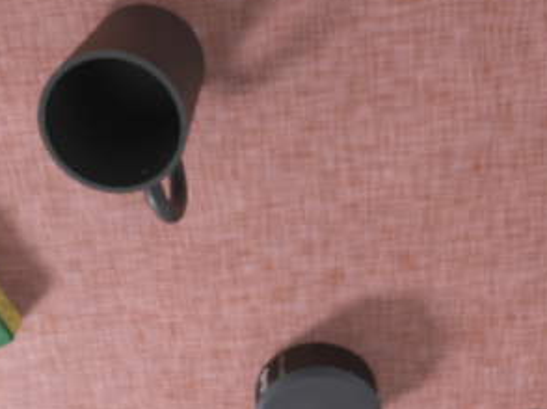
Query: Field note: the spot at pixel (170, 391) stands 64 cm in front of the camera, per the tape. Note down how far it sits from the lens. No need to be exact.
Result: 64 cm.
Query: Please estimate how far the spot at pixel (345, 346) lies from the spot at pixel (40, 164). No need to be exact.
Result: 29 cm.
